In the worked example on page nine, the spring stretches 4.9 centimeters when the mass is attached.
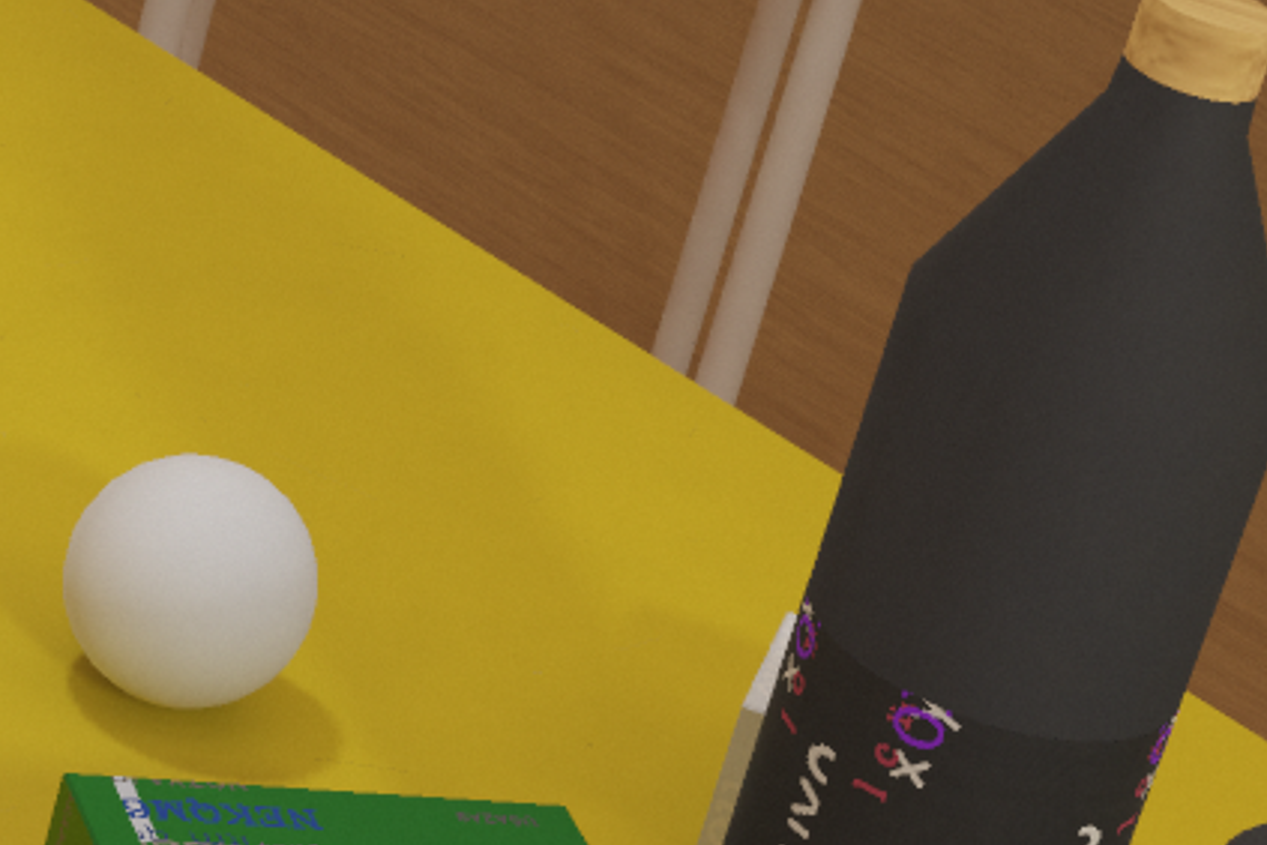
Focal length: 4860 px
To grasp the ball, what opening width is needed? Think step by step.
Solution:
Depth ~ 126.2 cm
Opposite edges: (64, 582), (316, 582)
Apparent size = 316 - 64 = 252 px
Real size = depth * apparent size / focal length = 126.2 * 252 / 4860 = 6.5 cm
